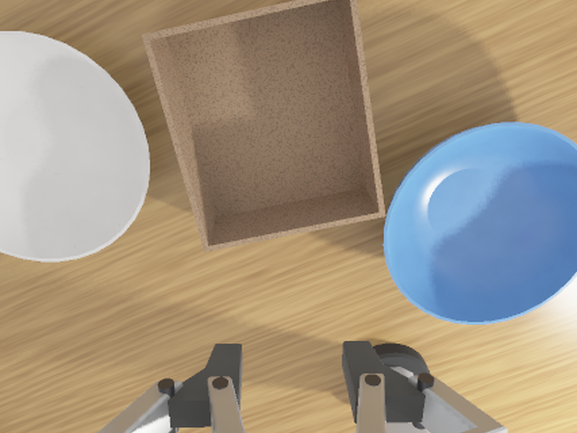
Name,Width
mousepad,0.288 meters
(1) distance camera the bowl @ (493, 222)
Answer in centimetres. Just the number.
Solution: 49.8
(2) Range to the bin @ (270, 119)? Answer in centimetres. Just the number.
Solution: 45.3
